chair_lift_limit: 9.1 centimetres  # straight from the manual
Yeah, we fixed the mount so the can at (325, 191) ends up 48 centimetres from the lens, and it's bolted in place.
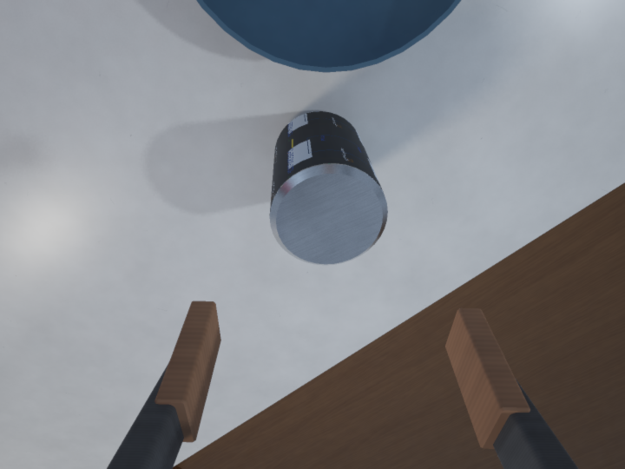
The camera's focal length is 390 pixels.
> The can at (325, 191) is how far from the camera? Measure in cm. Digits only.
48
